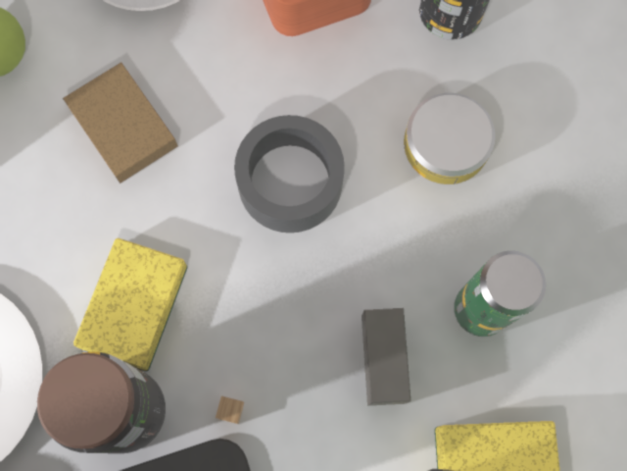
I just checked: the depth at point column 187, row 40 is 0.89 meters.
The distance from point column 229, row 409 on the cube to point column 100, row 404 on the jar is 0.159 meters.
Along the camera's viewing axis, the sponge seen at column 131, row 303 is 0.796 meters out.
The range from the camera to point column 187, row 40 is 0.89 meters.
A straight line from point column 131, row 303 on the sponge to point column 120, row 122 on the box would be 0.179 meters long.
